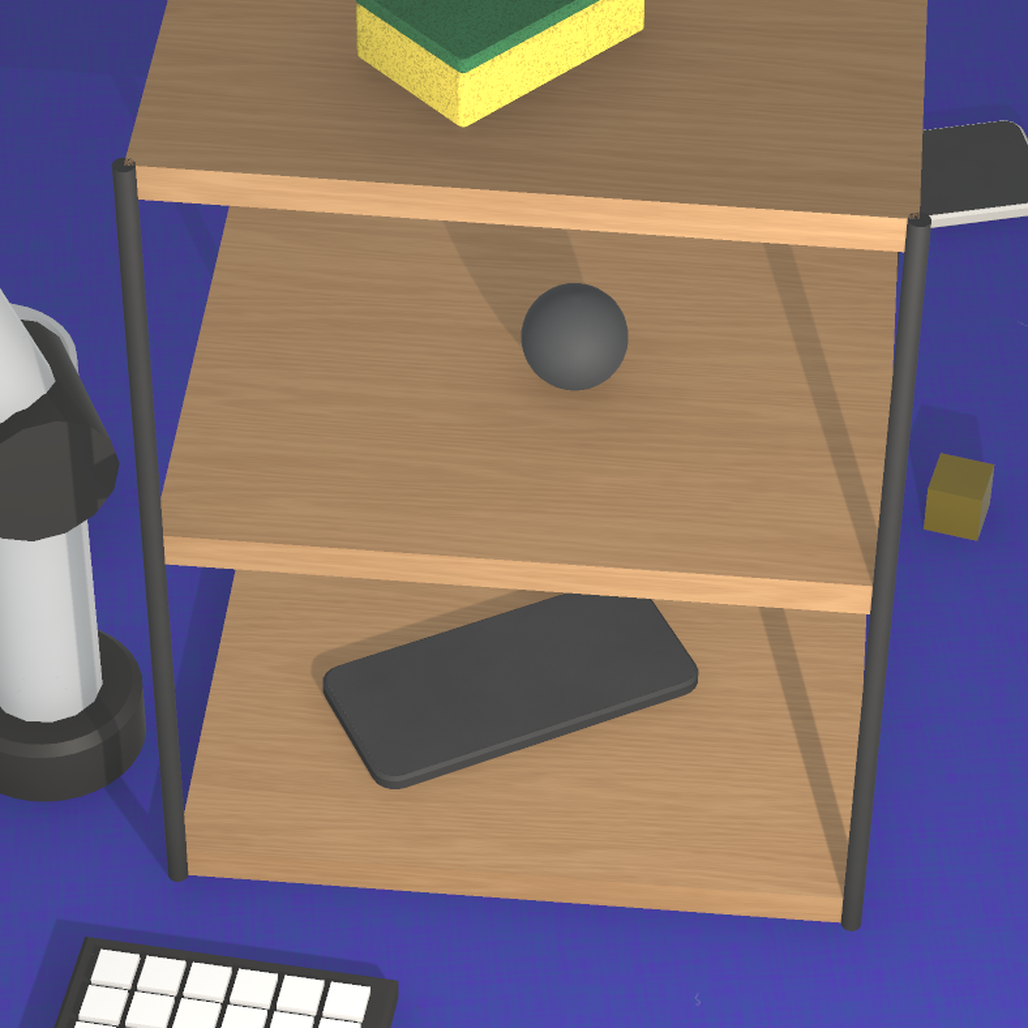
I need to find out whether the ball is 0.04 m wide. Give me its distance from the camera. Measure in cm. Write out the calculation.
Real size ≈ 4.2 cm
Opposite edges: (522, 336), (628, 336)
Size in the image = 628 - 522 = 106 px
Focal length ≈ 4020 px
Distance = focal length × real size / size in the image = 4020 × 4.2 / 106 = 159.3 cm
